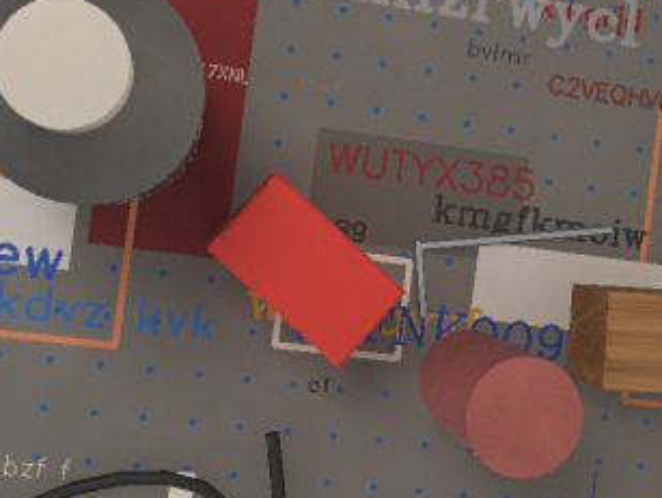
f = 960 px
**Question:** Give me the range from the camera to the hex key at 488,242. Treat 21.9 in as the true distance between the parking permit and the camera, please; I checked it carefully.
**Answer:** ~14.8 in

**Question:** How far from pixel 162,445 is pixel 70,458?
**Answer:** ~1.3 in

